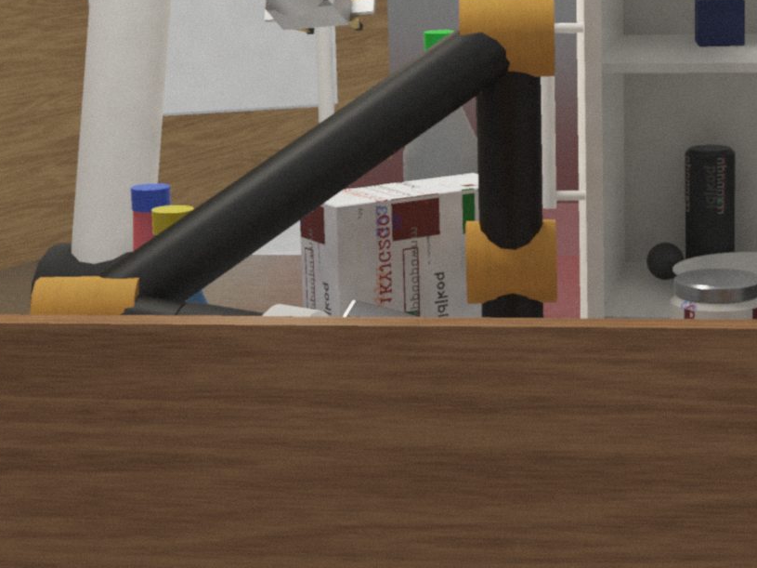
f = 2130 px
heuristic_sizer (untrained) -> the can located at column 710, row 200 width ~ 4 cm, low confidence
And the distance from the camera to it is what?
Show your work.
True size ≈ 5.1 cm
Edge pixels: (685, 202), (734, 202)
Size in the image = 734 - 685 = 49 px
Distance = focal length * true size / size in the image = 2130 * 5.1 / 49 = 221.7 cm
